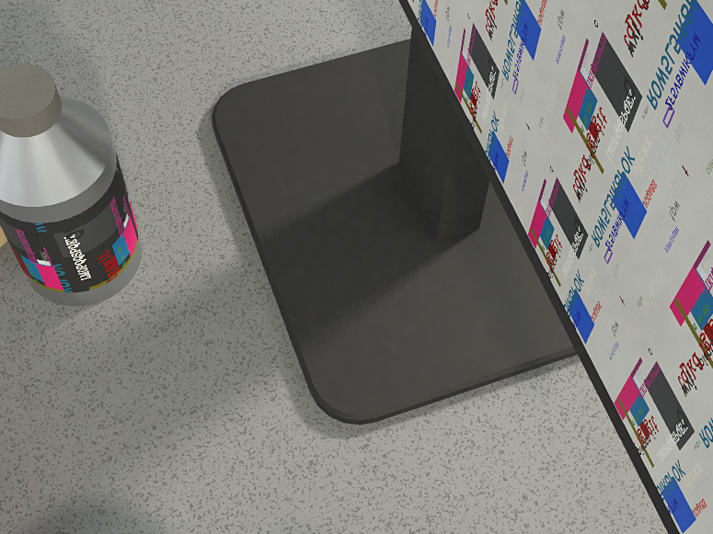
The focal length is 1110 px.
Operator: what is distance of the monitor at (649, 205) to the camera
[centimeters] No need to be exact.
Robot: 32
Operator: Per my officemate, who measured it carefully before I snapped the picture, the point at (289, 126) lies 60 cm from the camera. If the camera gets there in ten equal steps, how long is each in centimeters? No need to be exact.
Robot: 6
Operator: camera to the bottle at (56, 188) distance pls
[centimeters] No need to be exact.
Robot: 47
